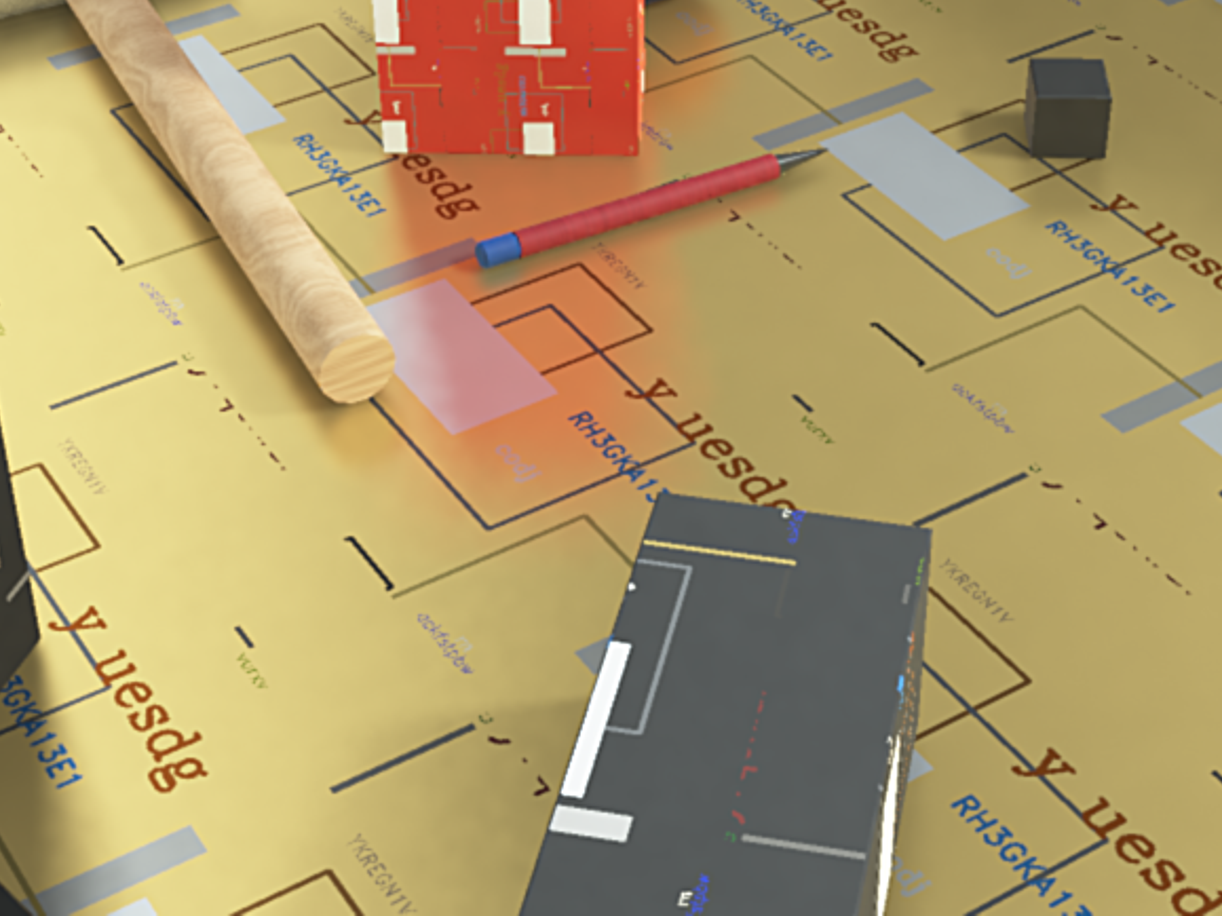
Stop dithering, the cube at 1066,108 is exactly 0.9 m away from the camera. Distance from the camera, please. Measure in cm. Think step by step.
Depth = 90.0 cm (your figure)
Answer: 90.0 cm
